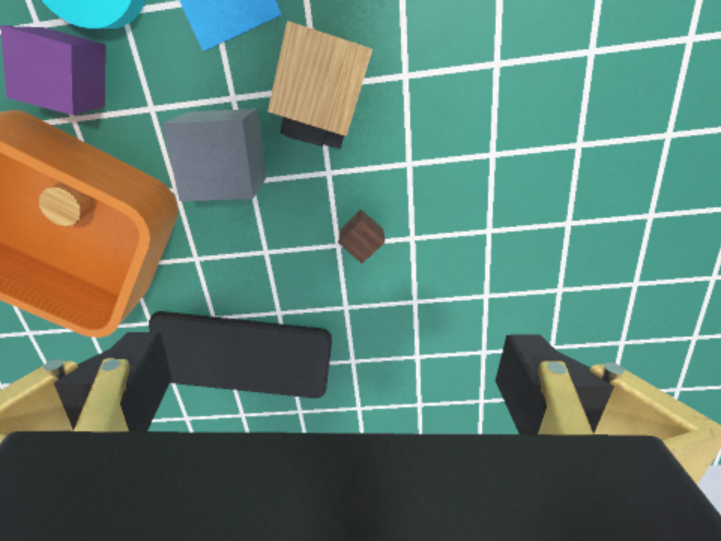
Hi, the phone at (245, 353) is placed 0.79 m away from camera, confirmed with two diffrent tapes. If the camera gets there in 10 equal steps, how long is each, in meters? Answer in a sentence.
It works out to 0.079 m.

